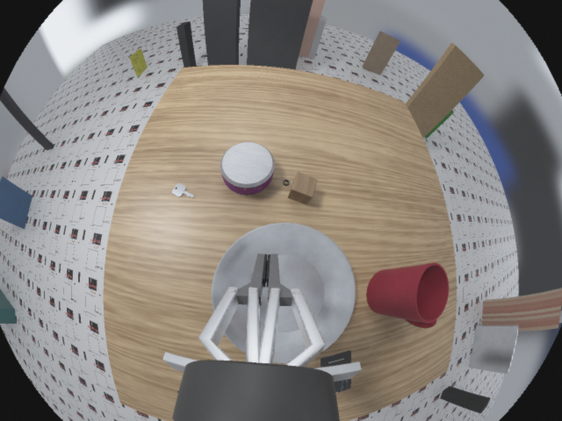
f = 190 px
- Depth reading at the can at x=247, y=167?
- 0.273 metres
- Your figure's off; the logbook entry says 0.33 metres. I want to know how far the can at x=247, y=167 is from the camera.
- 0.33 metres
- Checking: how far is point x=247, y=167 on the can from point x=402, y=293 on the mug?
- 0.336 metres
